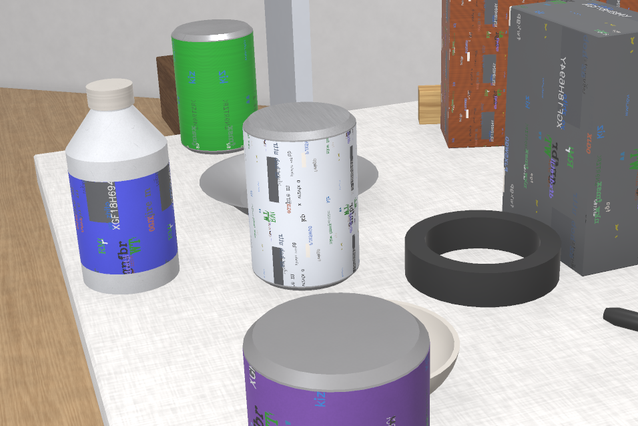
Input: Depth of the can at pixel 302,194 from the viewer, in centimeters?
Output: 65.4 centimeters
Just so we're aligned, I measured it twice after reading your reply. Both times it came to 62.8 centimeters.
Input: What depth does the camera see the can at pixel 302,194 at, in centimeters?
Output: 62.8 centimeters
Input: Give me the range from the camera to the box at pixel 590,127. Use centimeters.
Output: 62.5 centimeters
